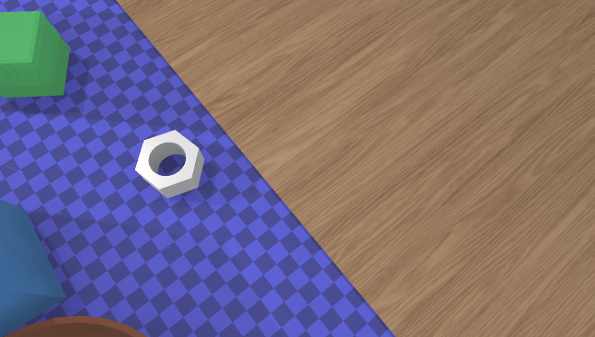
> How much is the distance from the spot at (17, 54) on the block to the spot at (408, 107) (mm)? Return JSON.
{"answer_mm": 875}
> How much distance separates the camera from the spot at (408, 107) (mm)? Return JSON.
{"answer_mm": 983}
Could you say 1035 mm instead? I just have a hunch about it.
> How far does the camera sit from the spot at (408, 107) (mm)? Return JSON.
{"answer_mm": 983}
